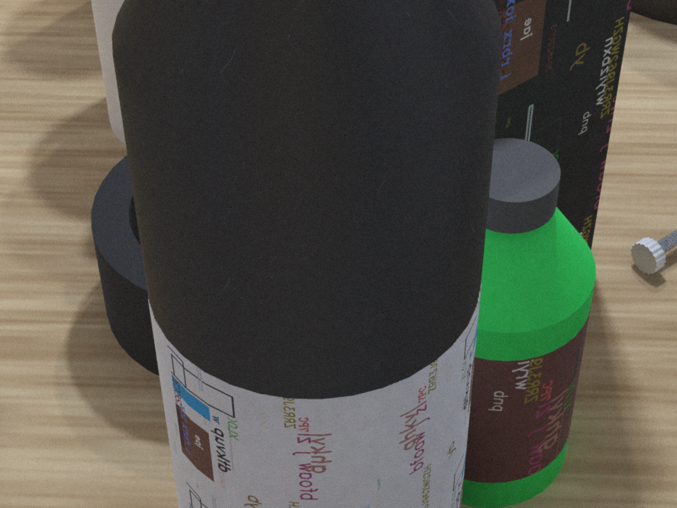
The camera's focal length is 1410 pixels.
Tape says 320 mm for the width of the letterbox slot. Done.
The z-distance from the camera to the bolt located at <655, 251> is 580 mm.
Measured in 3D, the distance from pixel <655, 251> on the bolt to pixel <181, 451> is 264 mm.
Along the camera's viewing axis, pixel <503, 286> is 438 mm out.
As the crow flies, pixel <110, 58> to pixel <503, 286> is 254 mm.
